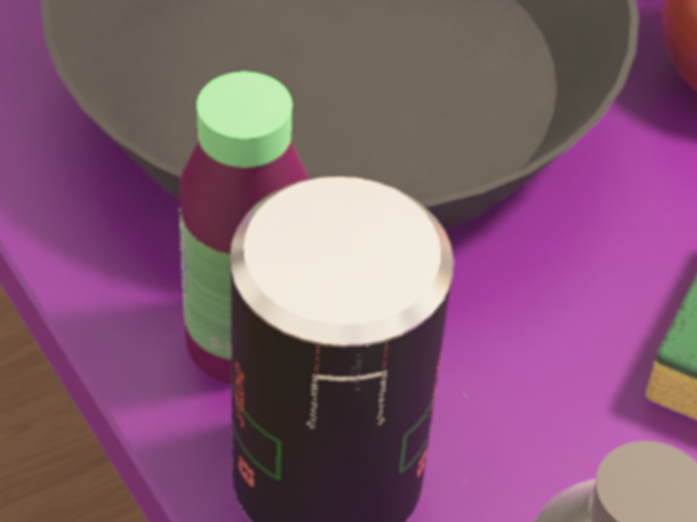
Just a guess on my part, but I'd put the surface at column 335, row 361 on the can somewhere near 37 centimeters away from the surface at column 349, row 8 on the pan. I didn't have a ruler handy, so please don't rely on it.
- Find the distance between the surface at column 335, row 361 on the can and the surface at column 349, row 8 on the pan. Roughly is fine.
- Taking depth into account, the surface at column 335, row 361 on the can and the surface at column 349, row 8 on the pan are 30 centimeters apart.
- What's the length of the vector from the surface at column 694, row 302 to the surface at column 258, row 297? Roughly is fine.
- Measured point to point, the surface at column 694, row 302 and the surface at column 258, row 297 are 20 centimeters apart.
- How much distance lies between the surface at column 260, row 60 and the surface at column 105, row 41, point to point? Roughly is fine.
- Going straight from the surface at column 260, row 60 to the surface at column 105, row 41 covers 7 centimeters.
